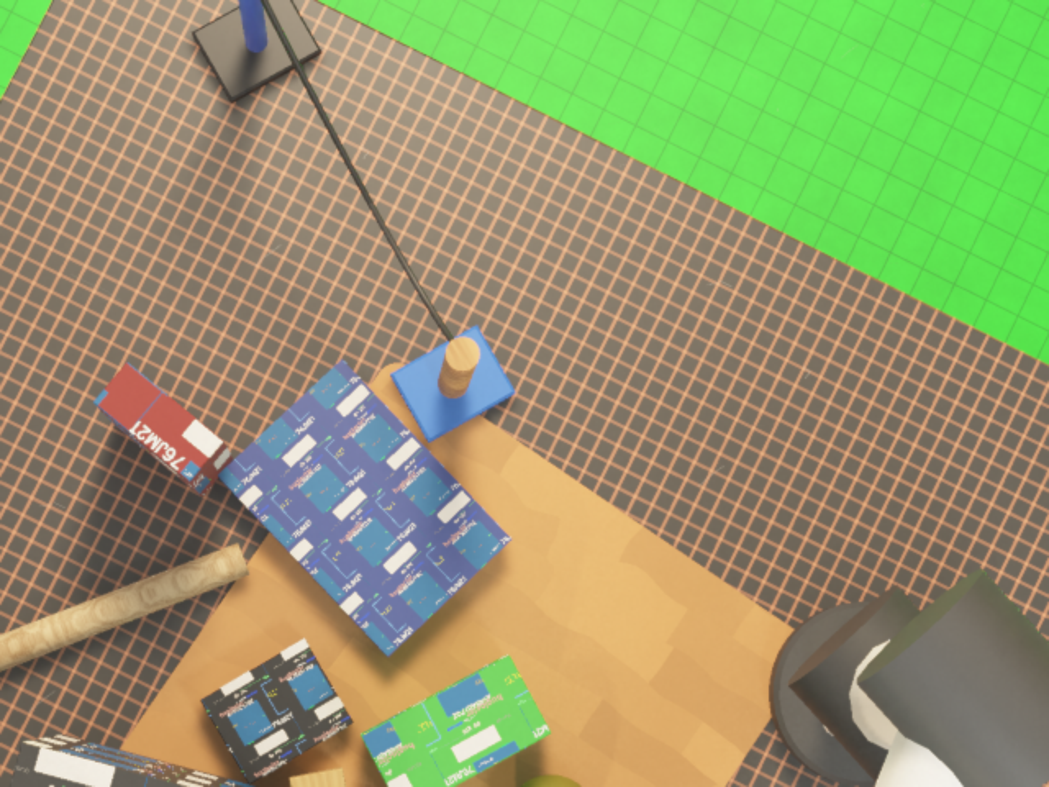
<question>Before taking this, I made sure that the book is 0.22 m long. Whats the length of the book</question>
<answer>0.22 m</answer>
